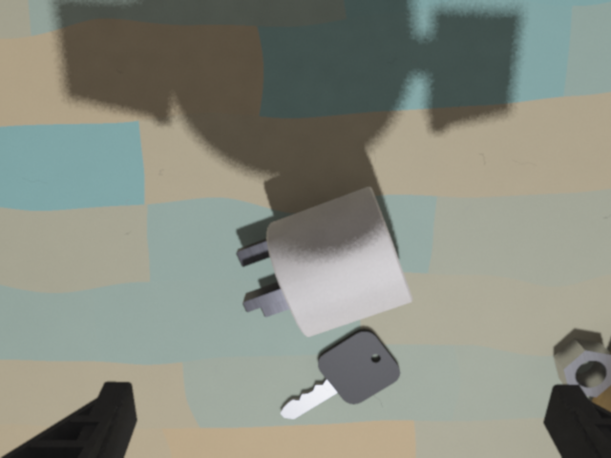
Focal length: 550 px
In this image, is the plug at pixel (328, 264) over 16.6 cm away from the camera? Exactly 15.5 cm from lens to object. nope
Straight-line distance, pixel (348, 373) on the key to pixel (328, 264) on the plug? 6.3 cm
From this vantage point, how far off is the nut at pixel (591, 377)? 19.7 cm
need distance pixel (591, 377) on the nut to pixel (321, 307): 10.9 cm
